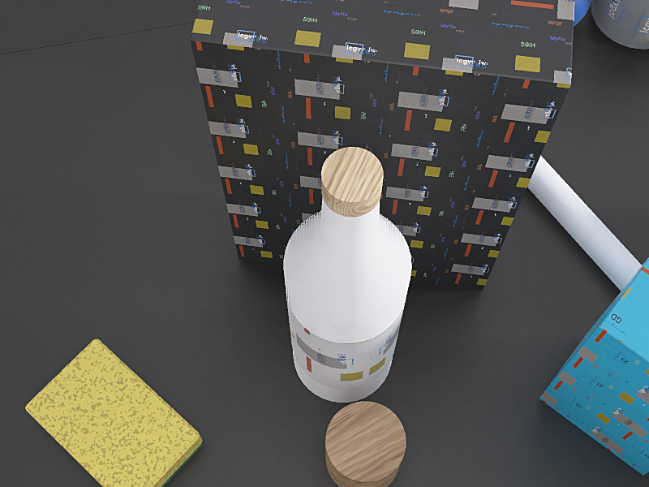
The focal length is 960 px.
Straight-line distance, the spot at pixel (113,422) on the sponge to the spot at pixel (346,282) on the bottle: 0.253 metres.
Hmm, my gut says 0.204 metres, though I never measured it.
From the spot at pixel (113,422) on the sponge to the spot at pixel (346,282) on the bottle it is 0.253 metres.
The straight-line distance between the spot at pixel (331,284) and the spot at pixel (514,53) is 0.158 metres.
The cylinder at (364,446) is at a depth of 0.654 metres.
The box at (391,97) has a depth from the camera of 0.52 metres.
